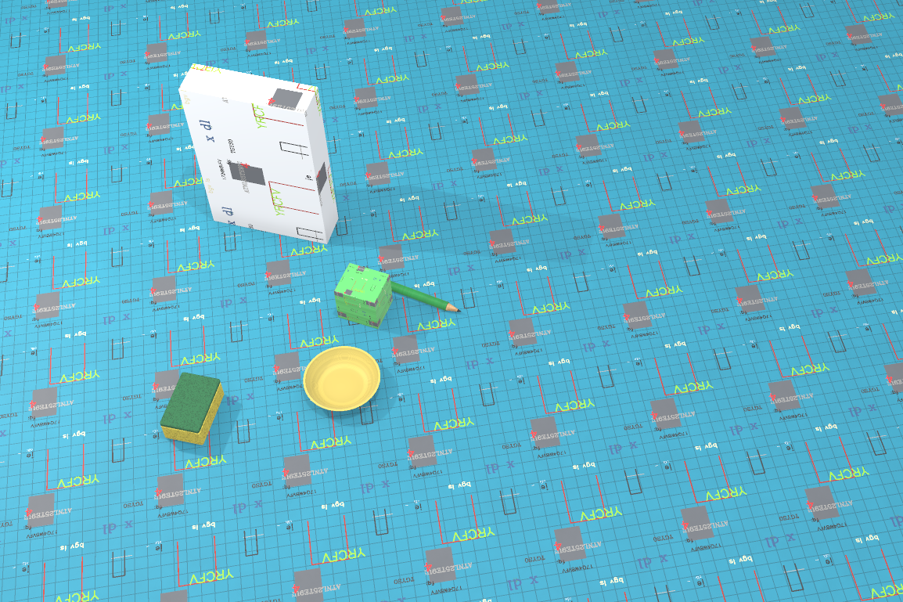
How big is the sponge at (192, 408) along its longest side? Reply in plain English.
Along its longest axis, the sponge at (192, 408) measures 0.3 feet.
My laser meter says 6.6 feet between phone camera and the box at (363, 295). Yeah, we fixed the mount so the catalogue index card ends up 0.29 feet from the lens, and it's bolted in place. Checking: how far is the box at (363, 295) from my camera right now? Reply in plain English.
The camera is separated from the box at (363, 295) by 6.6 feet.
